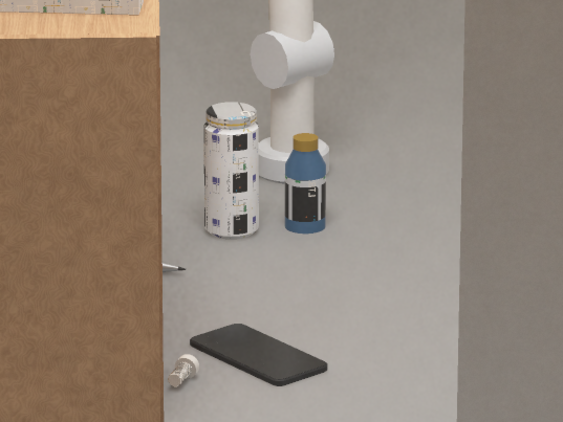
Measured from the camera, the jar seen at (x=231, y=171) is 4.51 metres away.
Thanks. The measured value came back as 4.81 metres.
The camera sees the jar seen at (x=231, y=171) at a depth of 4.81 metres.
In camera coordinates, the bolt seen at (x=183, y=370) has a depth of 4.41 metres.
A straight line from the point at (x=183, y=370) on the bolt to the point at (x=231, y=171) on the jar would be 0.47 metres long.
